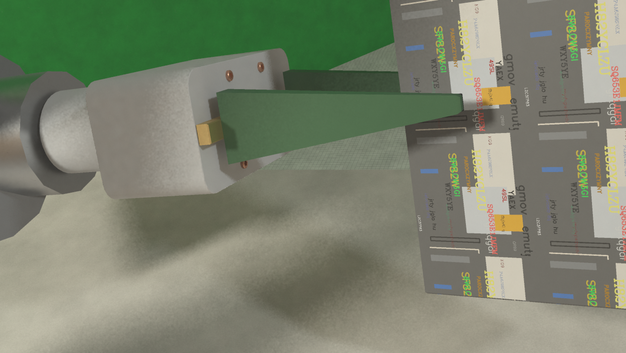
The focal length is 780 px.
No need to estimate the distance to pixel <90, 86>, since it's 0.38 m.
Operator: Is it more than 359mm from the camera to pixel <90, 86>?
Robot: yes
